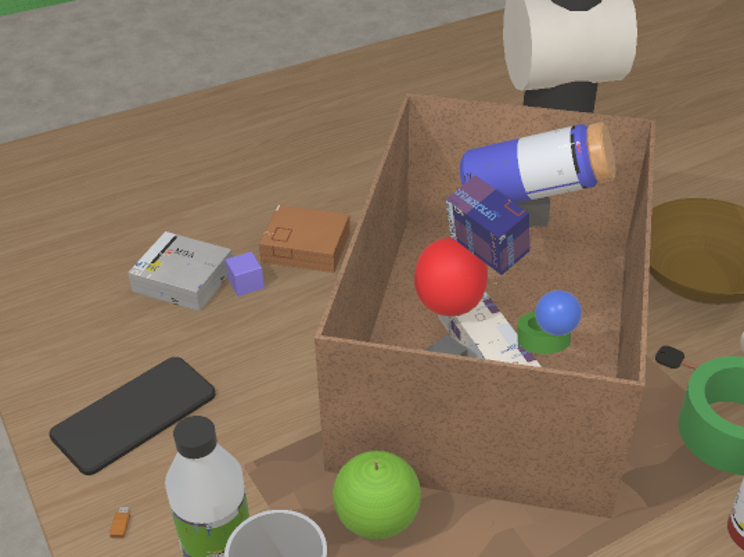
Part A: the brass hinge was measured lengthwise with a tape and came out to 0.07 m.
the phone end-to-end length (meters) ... 0.15
